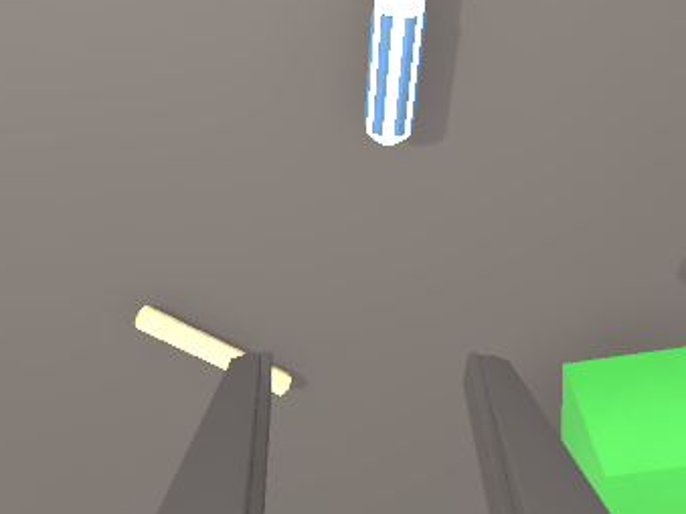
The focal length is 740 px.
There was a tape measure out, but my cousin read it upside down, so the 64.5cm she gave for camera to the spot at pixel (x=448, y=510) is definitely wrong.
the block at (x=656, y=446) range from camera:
27.2cm
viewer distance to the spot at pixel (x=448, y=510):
37.2cm
